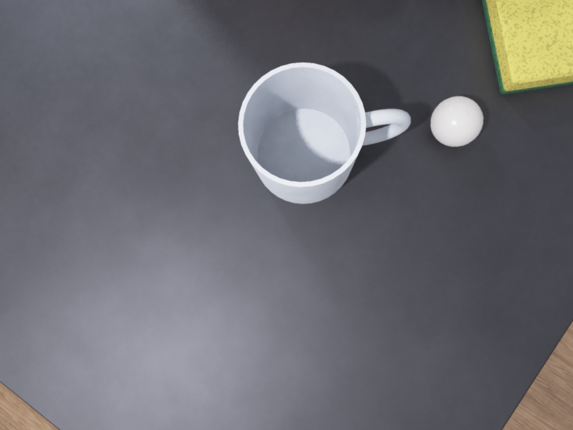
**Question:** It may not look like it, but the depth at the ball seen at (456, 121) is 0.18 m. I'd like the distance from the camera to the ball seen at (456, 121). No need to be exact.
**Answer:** 0.18 m.

